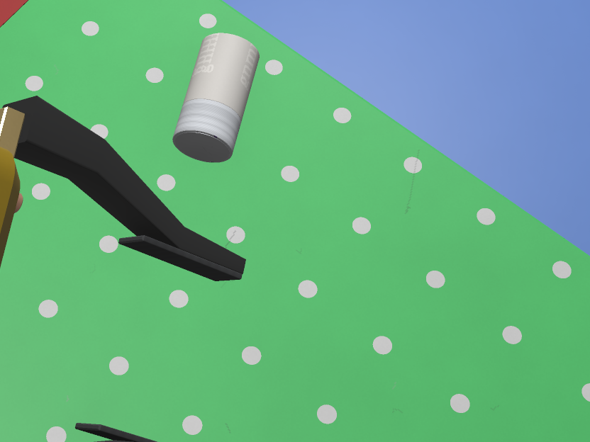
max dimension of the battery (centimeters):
5.6
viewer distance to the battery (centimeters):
59.9
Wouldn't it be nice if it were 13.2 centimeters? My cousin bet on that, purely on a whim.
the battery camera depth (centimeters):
59.9
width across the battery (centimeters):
2.6
